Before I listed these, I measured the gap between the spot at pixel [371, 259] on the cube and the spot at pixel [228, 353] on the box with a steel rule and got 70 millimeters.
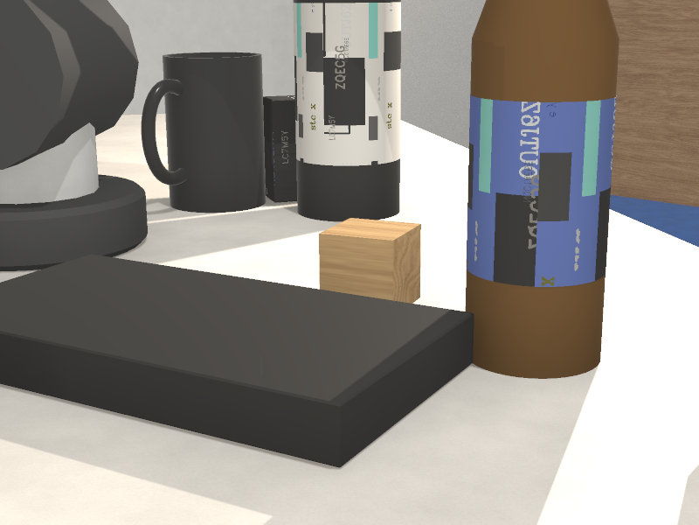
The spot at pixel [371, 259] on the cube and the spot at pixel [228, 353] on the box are 70 millimeters apart.
